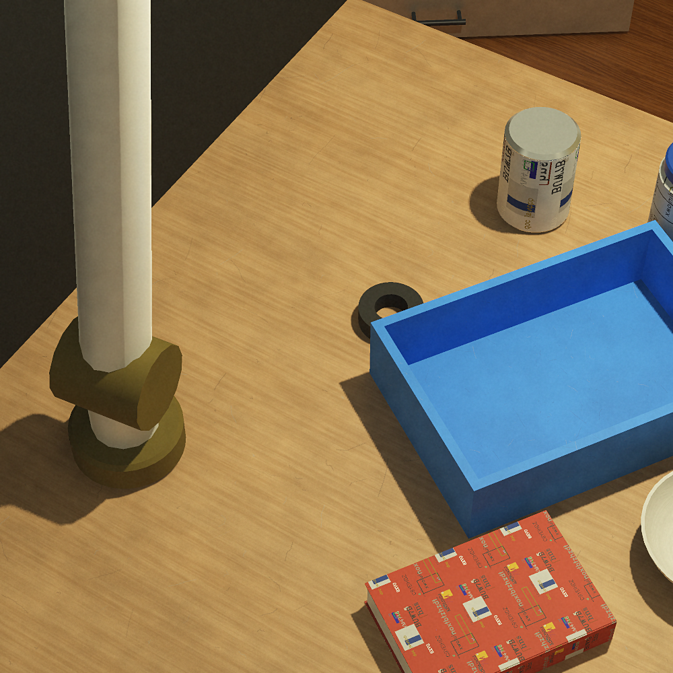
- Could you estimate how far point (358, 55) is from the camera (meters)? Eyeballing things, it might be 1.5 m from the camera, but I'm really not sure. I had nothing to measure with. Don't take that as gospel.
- Maybe 1.79 m.
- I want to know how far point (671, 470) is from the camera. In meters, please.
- Point (671, 470) sits about 1.44 m away.
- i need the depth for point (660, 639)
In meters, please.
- Point (660, 639) sits about 1.34 m away.
